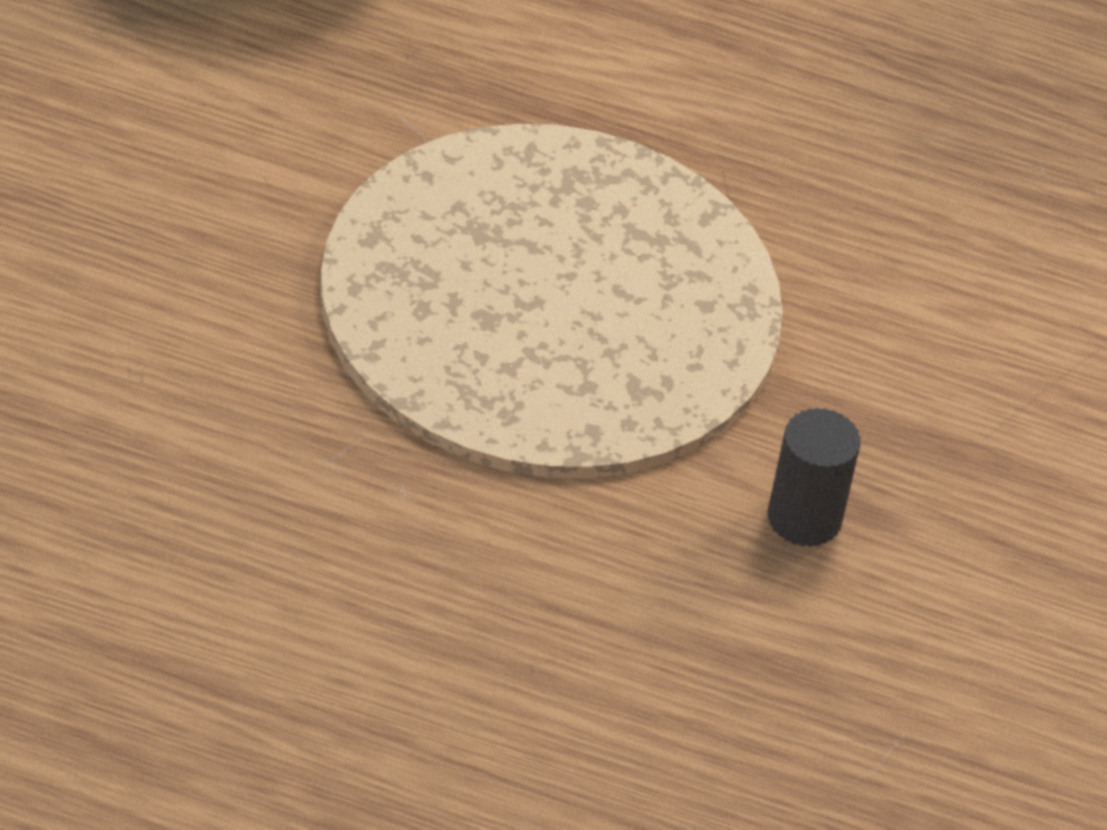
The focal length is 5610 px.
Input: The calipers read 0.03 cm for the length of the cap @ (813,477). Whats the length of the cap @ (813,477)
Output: Roughly 0.03 meters. The 0.03 cm figure must have the wrong number or unit.
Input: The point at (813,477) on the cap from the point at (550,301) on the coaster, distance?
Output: 0.09 meters
